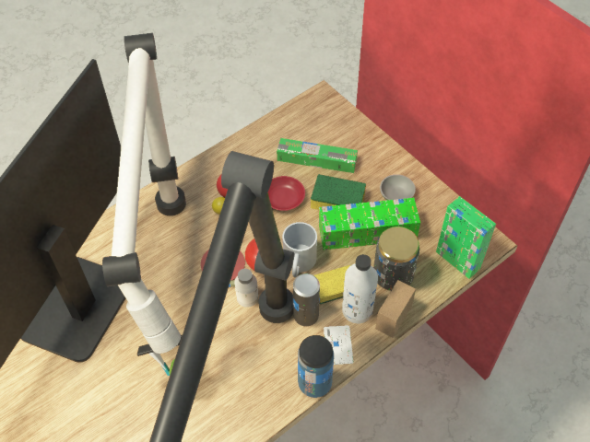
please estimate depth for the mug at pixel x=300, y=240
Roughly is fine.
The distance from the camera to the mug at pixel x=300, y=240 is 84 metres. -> That 84 metres doesn't fit this picture. I'd estimate 1.8 metres.
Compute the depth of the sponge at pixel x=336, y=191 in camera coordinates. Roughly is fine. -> Around 1.8 metres.
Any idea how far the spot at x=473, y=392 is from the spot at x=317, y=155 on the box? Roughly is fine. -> Around 1.1 metres.
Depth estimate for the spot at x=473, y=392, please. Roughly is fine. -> Around 2.5 metres.
